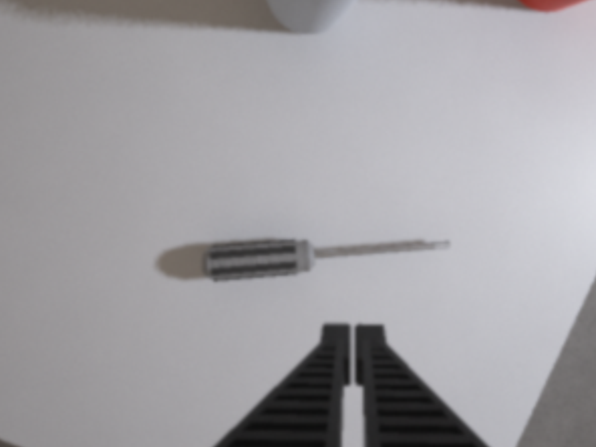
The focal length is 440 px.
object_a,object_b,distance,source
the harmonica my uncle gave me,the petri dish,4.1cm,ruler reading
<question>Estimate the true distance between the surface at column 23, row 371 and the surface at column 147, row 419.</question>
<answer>Somewhere around 7cm.</answer>
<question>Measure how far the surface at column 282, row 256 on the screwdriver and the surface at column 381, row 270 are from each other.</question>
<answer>I'd say 6.2cm.</answer>
